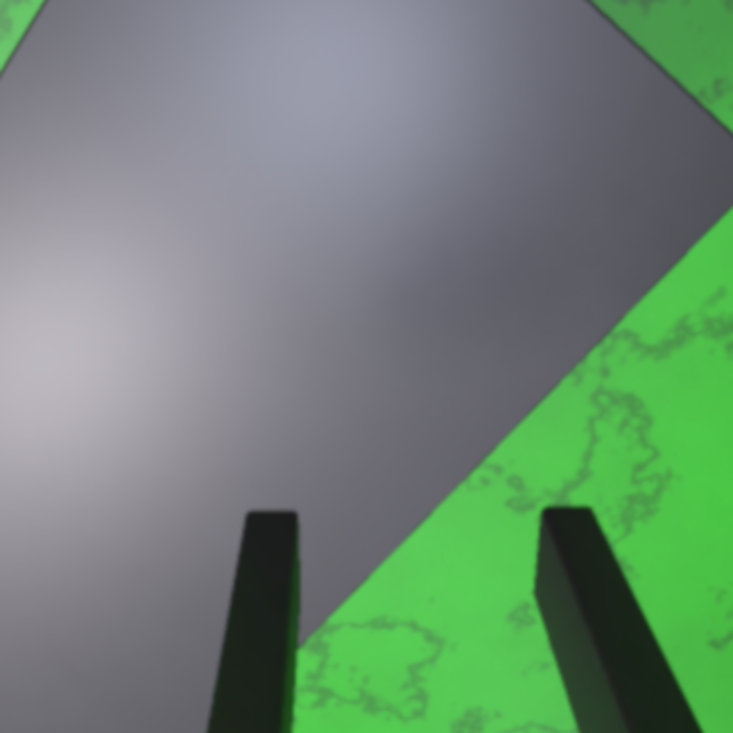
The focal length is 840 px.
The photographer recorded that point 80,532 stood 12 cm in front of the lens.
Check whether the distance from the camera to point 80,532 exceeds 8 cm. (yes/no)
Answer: yes
